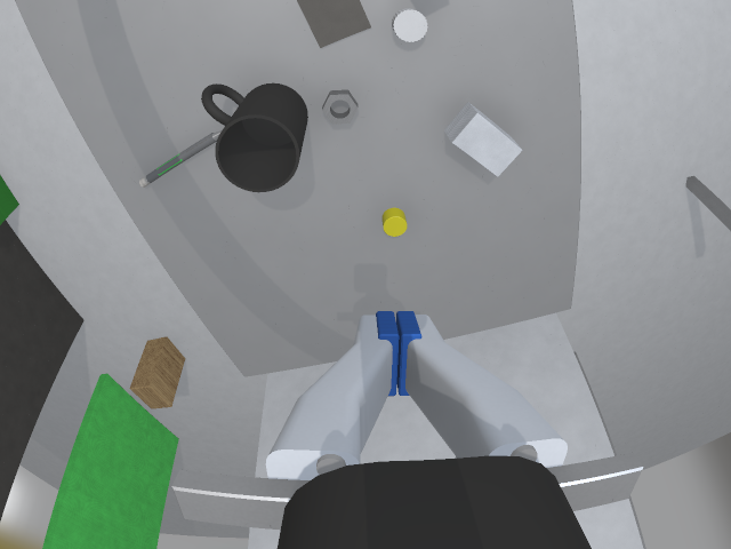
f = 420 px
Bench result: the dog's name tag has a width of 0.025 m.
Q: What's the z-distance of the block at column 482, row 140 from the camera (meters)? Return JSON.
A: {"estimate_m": 0.41}
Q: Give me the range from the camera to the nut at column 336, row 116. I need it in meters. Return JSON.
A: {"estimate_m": 0.415}
